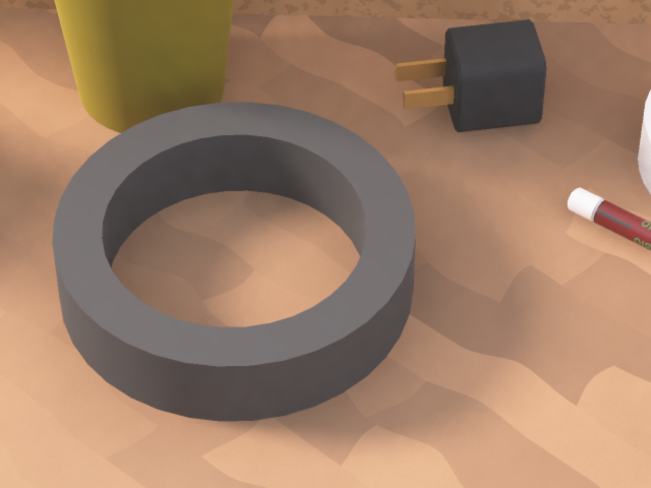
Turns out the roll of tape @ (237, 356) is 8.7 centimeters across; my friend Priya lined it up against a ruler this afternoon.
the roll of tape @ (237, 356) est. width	8.7 centimeters
